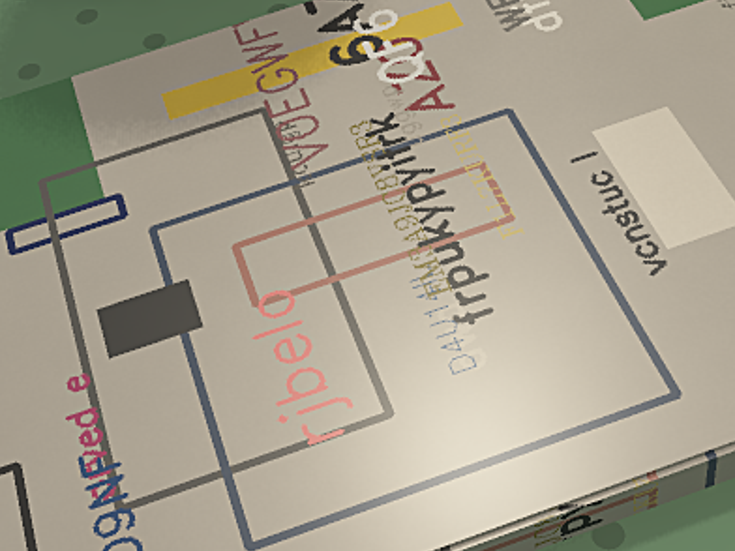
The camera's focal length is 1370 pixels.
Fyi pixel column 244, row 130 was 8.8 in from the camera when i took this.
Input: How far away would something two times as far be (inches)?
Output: That would be 17.6 in.
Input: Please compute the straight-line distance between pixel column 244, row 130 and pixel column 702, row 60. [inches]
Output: Straight line: 2.9 in.
